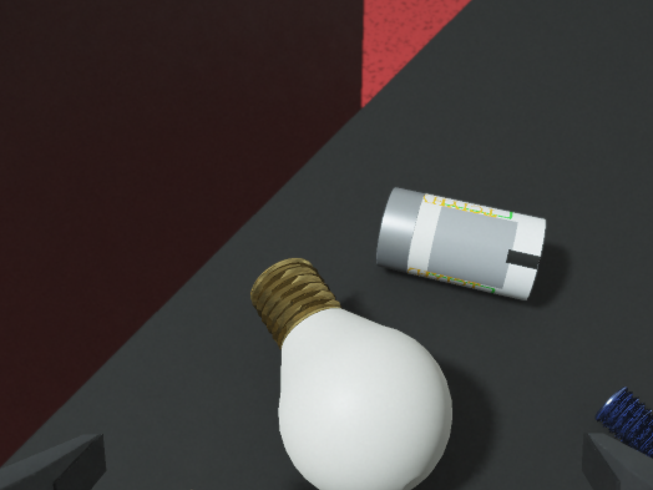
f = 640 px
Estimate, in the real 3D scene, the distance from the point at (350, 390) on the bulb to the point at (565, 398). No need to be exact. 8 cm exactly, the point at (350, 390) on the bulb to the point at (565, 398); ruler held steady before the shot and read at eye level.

8 cm

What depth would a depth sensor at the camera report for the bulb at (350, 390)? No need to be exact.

14 cm

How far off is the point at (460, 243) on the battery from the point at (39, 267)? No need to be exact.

34 cm

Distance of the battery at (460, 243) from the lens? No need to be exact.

20 cm

